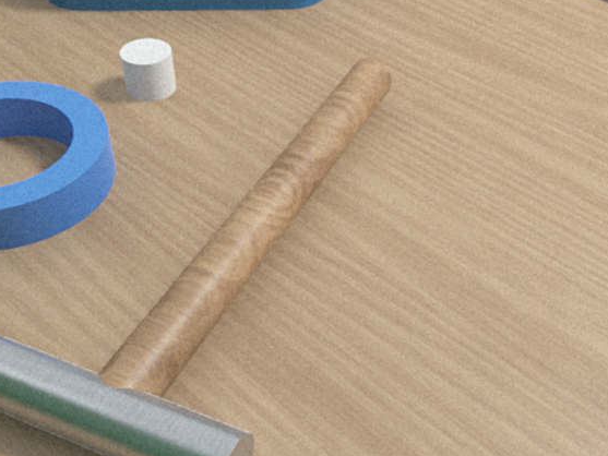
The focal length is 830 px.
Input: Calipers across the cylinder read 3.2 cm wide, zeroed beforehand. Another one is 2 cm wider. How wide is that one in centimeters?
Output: 5.2 cm
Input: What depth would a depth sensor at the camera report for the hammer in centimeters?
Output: 38.2 cm
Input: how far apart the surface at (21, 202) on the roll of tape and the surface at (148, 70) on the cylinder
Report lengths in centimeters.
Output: 14.8 cm
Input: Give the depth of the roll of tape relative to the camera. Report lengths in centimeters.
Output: 43.9 cm
